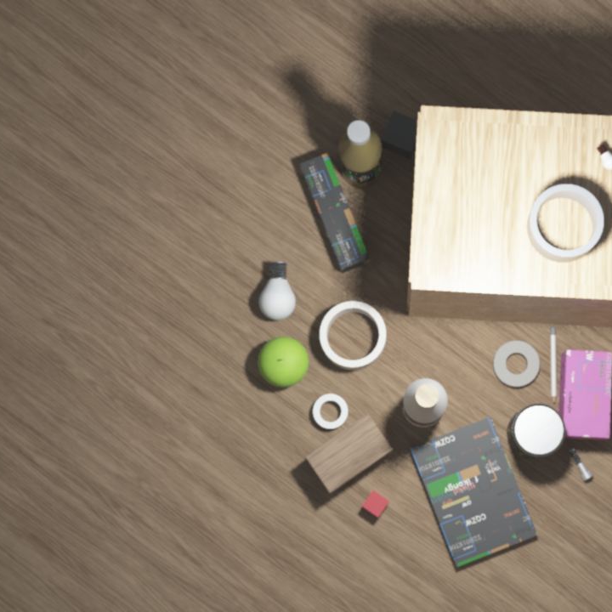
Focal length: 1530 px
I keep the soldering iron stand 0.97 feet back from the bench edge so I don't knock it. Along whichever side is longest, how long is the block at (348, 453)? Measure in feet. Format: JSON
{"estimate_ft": 0.3}
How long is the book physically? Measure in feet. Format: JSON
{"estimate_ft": 0.6}
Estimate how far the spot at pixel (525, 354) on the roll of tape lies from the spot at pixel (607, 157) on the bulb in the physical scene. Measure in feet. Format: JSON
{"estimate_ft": 1.2}
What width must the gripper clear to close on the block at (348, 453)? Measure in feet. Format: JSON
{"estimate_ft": 0.2}
